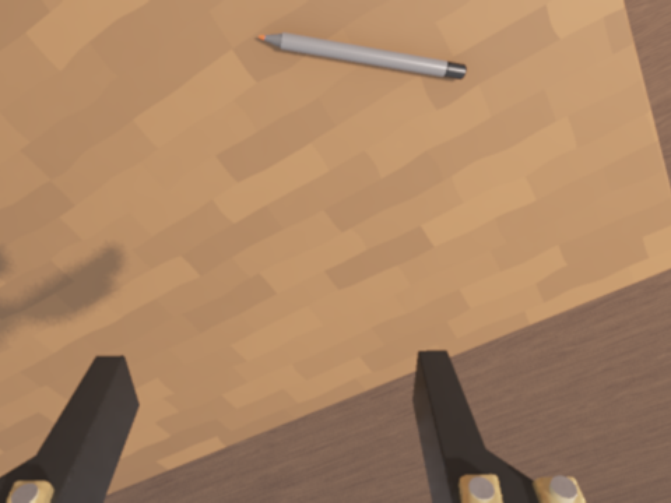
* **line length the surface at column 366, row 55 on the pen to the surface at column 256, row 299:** 23.6 centimetres.
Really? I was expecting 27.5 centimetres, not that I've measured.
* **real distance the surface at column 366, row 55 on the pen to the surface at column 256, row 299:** 23.6 centimetres.
